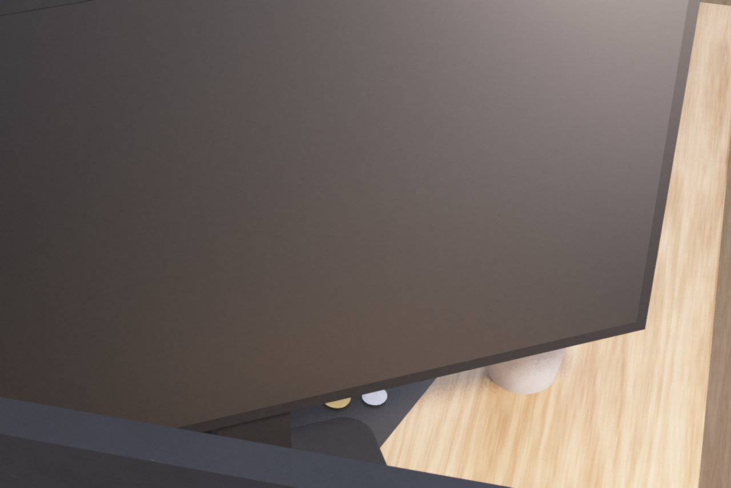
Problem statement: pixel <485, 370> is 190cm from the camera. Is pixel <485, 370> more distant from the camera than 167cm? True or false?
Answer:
true
